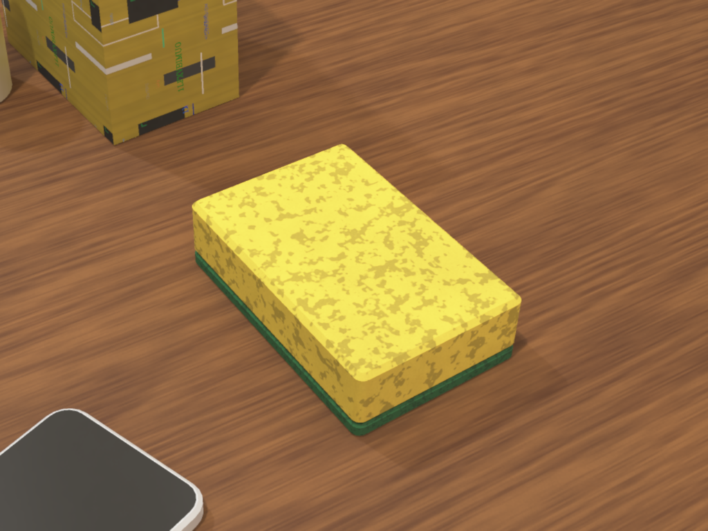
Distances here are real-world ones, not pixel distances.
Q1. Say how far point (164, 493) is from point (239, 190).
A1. Approximately 13.3 cm

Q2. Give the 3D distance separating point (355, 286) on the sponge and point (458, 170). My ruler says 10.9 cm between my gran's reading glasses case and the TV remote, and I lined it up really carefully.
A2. Approximately 12.5 cm

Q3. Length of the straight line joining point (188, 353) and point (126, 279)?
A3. Approximately 4.9 cm

